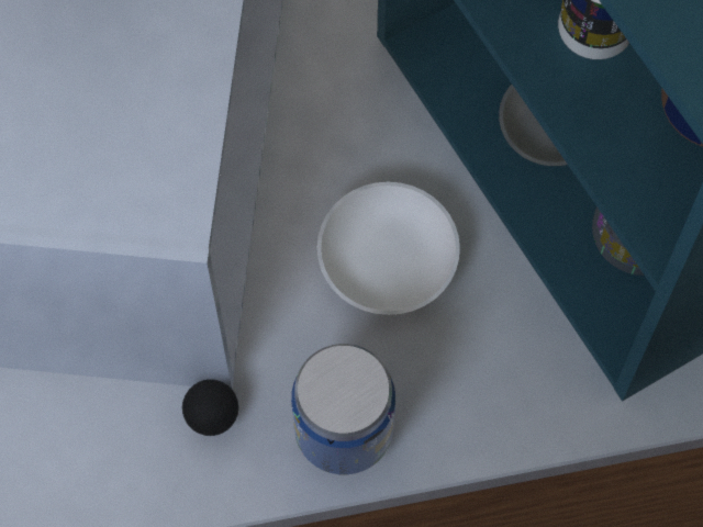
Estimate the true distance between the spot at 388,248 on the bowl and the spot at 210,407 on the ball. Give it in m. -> That's roughly 0.18 m.
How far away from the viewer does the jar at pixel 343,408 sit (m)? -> Around 1.27 m.
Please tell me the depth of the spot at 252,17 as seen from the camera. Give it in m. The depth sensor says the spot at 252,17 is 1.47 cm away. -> I think there's been a mix-up: it looks like 1.47 m, not 1.47 cm.
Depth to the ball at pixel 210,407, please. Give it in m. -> Around 1.33 m.
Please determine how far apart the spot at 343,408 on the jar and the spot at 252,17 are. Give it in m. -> Estimated: 0.36 m.
